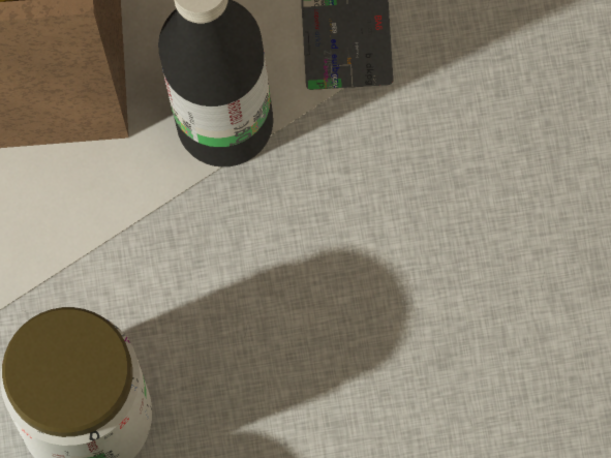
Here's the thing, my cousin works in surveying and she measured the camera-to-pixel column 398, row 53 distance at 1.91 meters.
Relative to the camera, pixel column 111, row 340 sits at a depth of 1.76 meters.
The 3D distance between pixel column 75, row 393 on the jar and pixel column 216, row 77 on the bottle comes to 0.18 meters.
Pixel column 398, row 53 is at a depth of 1.91 meters.
